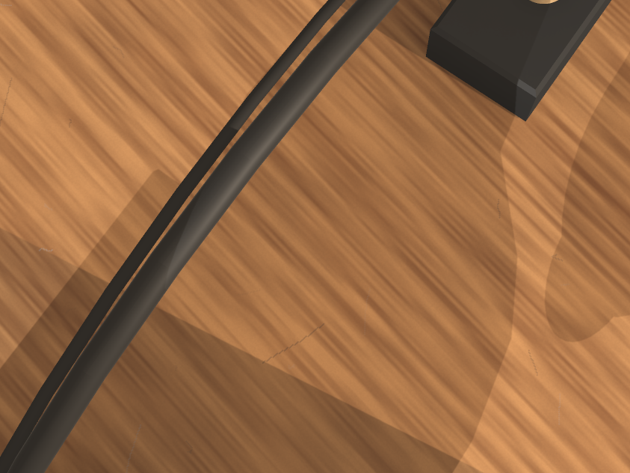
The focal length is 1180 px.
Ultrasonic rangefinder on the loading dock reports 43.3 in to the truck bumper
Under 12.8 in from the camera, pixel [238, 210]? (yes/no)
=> no
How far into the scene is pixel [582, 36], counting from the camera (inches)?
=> ~19.6 in
